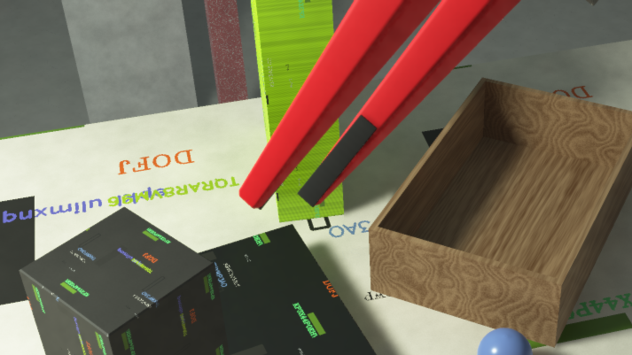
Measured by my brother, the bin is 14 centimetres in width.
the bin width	14 centimetres
